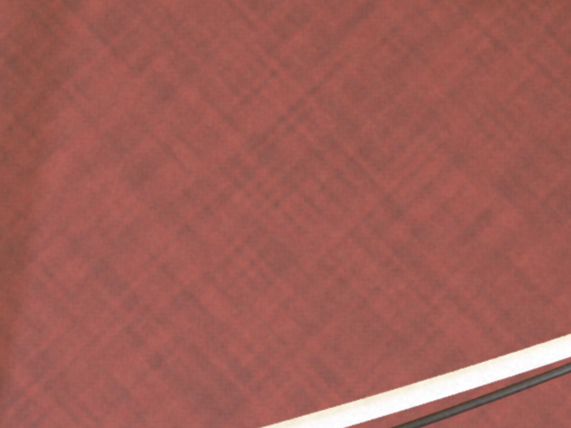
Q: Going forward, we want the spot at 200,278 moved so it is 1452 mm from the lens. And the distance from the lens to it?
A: 953 mm
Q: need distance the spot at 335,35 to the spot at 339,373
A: 134 mm
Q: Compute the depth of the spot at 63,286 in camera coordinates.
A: 953 mm
